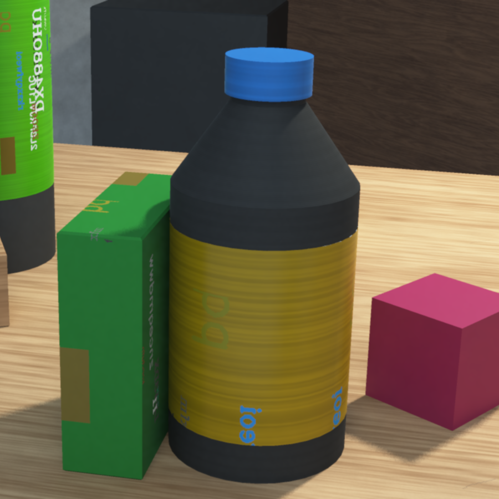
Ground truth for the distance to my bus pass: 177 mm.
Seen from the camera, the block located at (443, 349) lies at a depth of 444 mm.
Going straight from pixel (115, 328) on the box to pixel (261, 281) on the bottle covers 52 mm.
